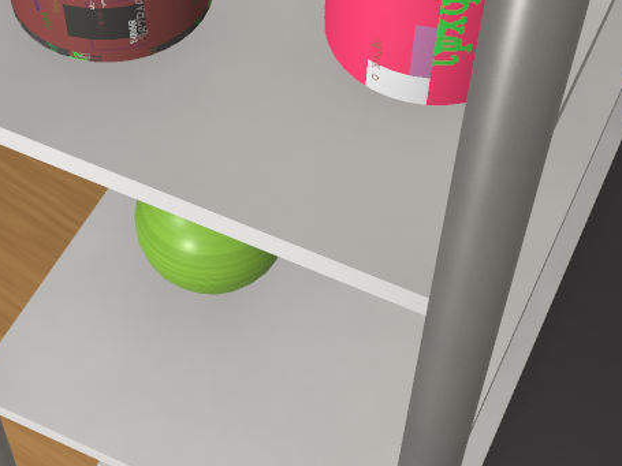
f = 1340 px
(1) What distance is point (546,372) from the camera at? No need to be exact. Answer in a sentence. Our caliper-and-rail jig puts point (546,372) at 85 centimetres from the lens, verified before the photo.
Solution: The answer is 85 centimetres.
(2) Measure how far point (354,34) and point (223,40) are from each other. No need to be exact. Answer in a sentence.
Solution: I get 5 centimetres.
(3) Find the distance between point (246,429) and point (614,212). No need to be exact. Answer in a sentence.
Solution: I get 43 centimetres.
